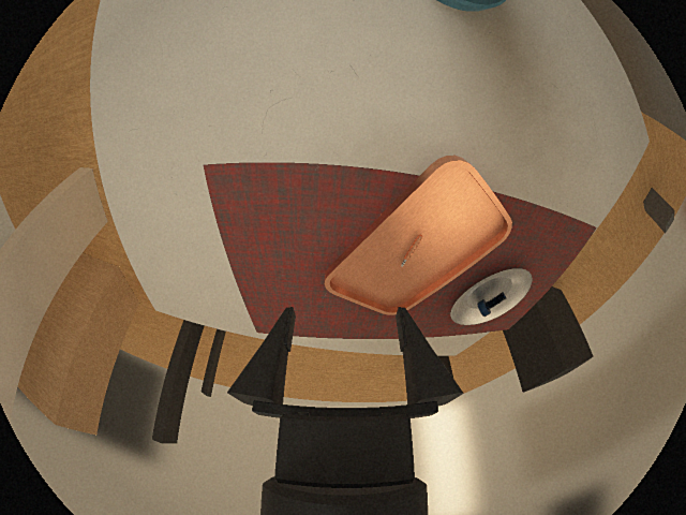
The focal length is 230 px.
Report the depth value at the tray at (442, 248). 10.8 inches
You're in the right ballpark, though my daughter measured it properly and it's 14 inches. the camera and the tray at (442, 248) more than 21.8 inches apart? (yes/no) no
